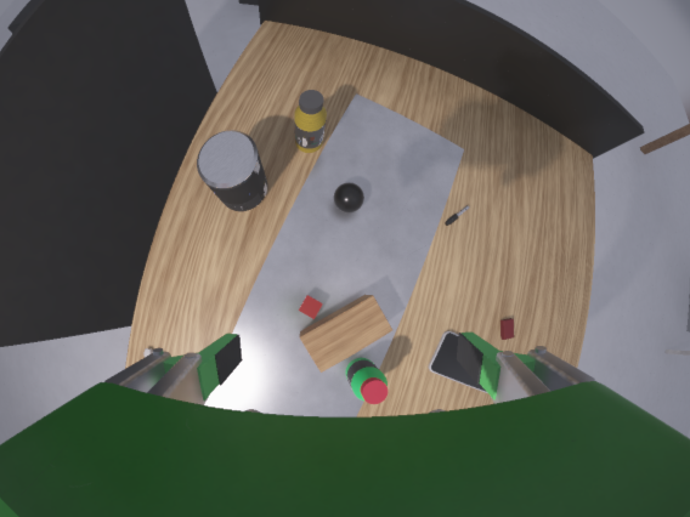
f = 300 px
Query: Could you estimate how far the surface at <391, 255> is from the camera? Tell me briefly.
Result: The surface at <391, 255> sits 43 cm from the camera.
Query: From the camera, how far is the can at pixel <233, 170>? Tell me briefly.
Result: The can at pixel <233, 170> sits 30.5 cm from the camera.
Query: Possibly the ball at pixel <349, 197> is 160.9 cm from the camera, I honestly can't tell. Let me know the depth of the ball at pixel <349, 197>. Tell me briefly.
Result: Relative to the camera, the ball at pixel <349, 197> sits at a depth of 38.7 cm.
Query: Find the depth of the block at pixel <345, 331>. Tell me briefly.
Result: The block at pixel <345, 331> is at a depth of 35.6 cm.
